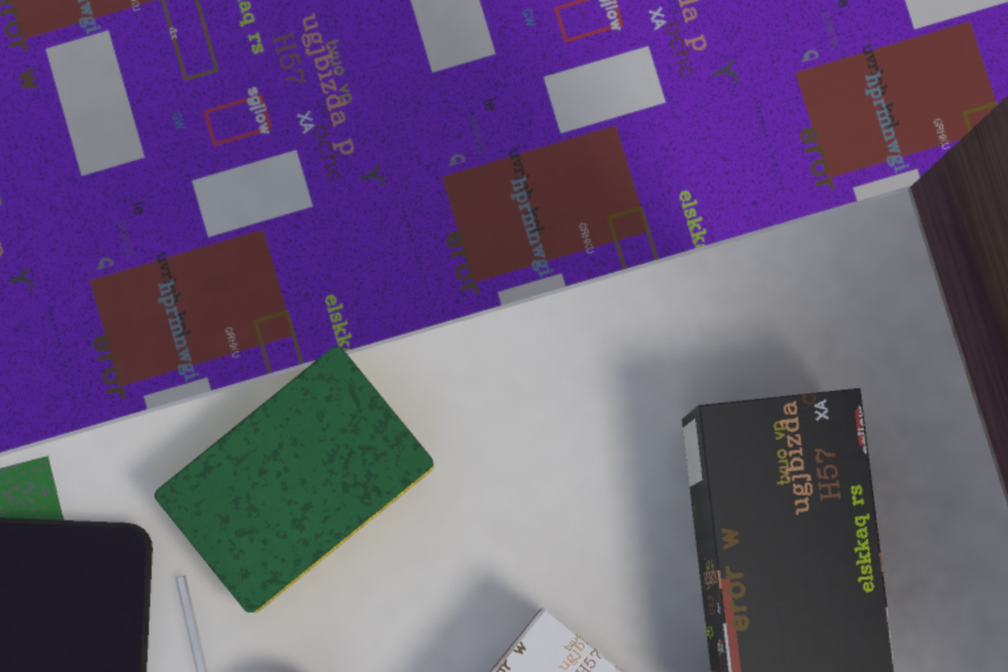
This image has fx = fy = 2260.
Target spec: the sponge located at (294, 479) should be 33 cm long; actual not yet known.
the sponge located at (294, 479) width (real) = 6.8 cm
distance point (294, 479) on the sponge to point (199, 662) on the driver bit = 9.2 cm
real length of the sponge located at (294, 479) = 10.3 cm
